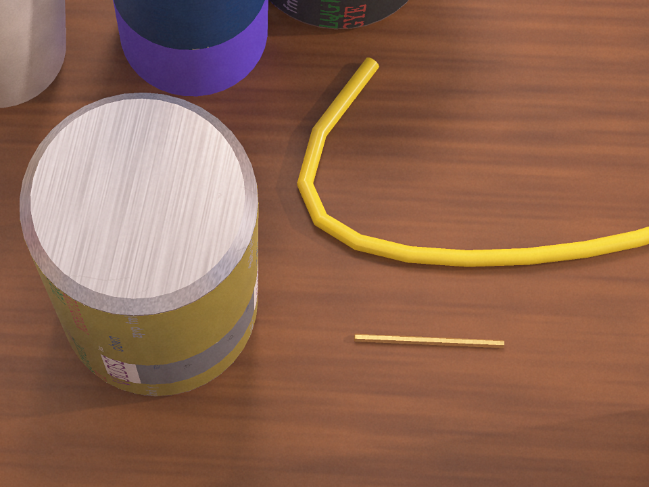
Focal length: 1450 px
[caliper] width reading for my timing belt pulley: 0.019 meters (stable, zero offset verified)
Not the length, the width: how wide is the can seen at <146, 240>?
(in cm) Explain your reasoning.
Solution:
Distance: about 44.9 cm
Endpoints: (26, 244), (257, 244)
Span in pixels = 257 - 26 = 231 px
True span = distance * span in pixels / focal length = 44.9 * 231 / 1450 = 7.2 cm
